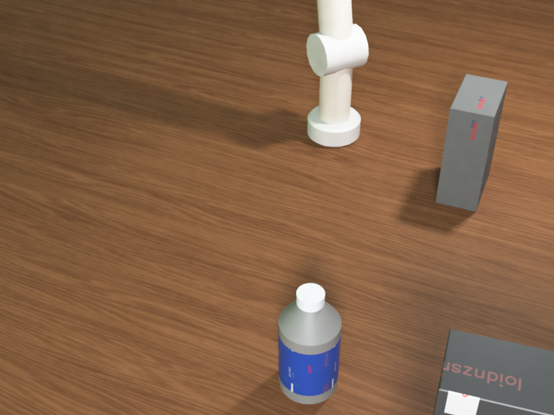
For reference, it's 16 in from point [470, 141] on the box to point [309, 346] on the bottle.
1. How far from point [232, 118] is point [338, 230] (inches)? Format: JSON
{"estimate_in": 12.9}
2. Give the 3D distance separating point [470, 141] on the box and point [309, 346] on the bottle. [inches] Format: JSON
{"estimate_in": 16}
